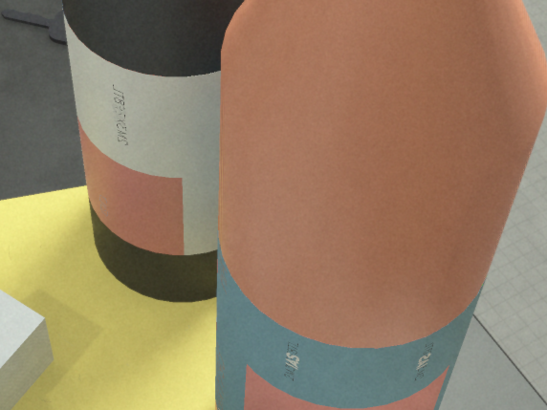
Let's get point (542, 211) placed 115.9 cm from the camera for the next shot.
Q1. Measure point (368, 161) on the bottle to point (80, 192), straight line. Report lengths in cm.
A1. 30.9 centimetres

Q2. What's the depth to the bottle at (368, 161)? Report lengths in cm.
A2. 27.8 centimetres

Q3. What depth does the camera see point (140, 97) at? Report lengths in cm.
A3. 41.6 centimetres

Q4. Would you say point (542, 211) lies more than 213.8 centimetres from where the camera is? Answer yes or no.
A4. no

